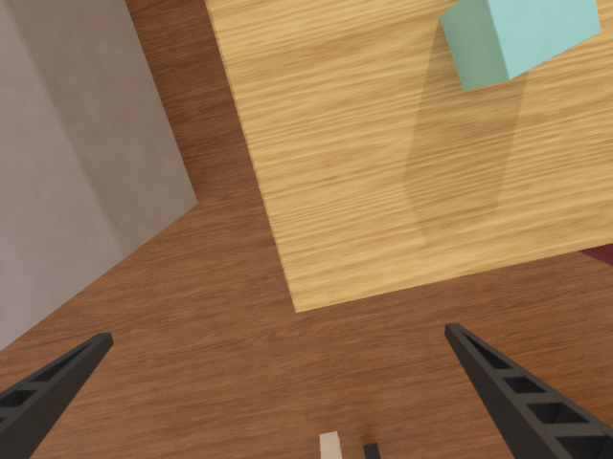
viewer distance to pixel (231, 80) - 19.9 cm.
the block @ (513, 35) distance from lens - 15.2 cm.
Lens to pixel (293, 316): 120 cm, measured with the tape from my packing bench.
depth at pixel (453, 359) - 128.2 cm.
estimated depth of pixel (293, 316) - 120 cm.
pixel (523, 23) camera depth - 15.6 cm.
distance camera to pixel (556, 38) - 15.8 cm.
